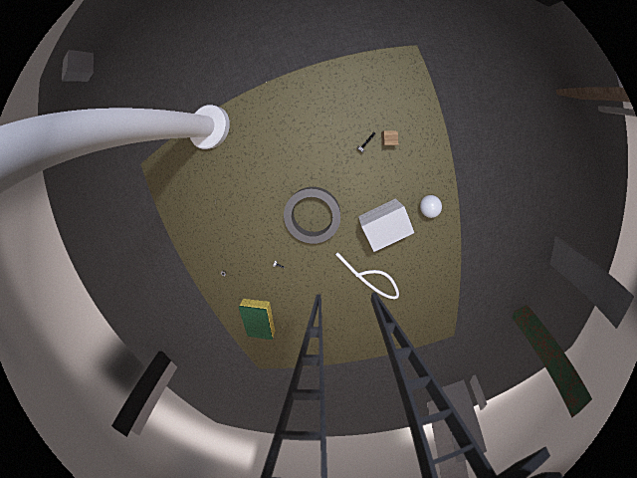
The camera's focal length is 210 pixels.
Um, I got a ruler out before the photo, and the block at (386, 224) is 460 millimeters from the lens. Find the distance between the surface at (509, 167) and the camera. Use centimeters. Approximately 123.7 centimetres.
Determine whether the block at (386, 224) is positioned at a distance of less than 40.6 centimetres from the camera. No.
